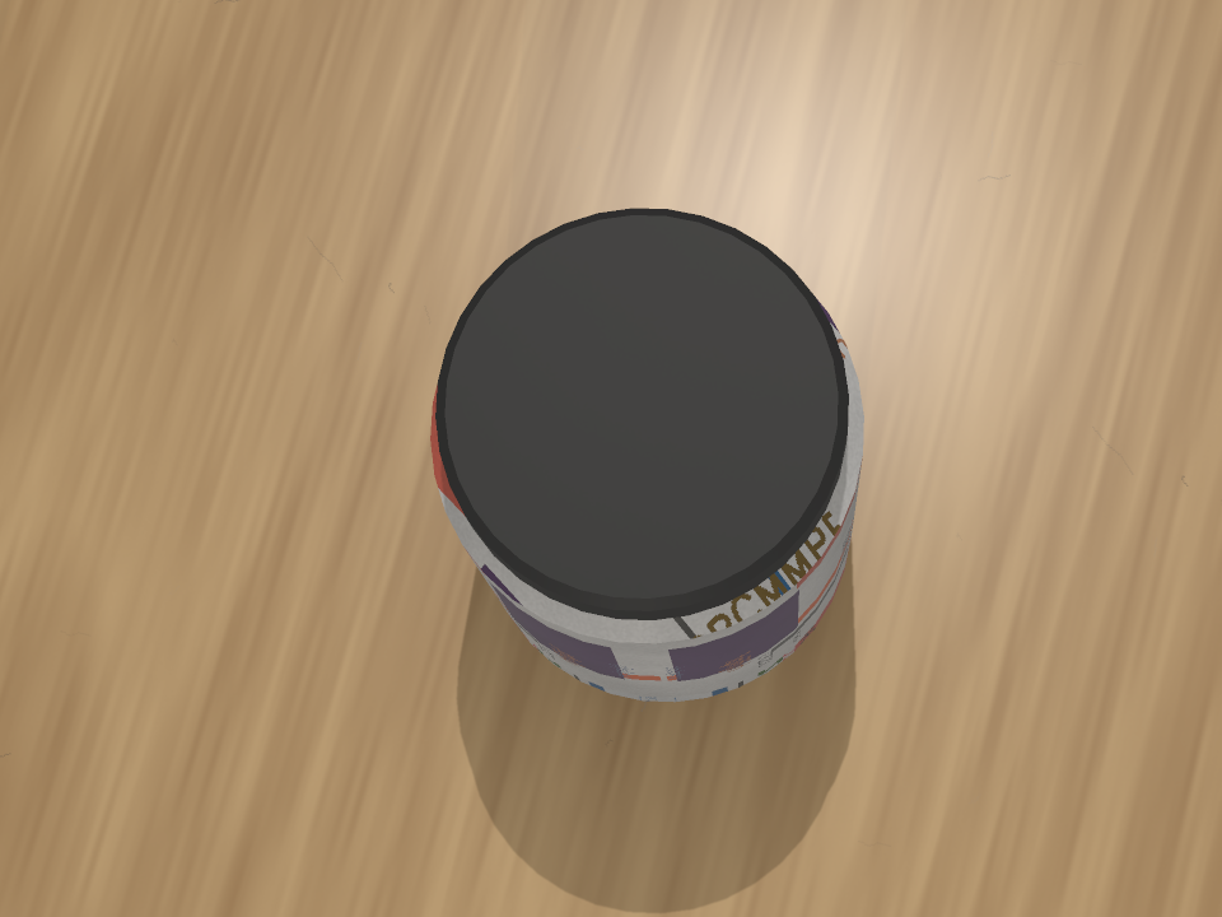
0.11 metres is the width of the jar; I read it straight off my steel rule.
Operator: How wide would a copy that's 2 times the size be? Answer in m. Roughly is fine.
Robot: That would be 0.22 metres.
